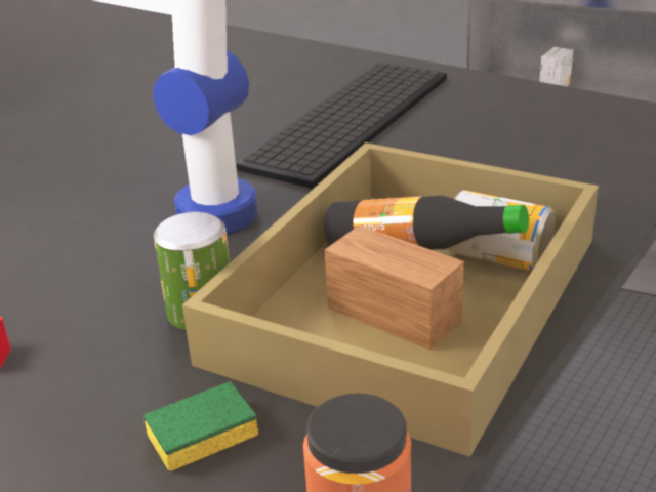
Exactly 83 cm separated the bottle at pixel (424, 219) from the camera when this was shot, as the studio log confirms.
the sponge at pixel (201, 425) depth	69 cm
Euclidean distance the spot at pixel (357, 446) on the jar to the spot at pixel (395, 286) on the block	24 cm
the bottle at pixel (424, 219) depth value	83 cm
